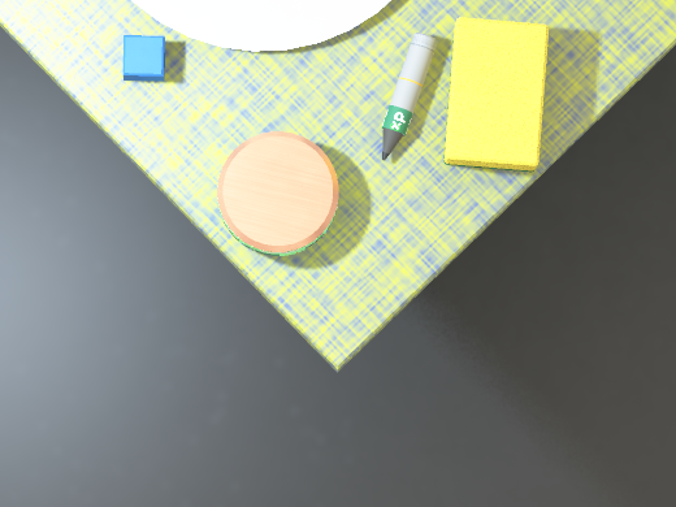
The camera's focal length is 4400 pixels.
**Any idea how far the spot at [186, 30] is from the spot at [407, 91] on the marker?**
0.5ft or so.

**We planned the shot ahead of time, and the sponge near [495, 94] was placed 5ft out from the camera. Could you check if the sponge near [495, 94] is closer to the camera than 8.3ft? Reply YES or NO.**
YES.

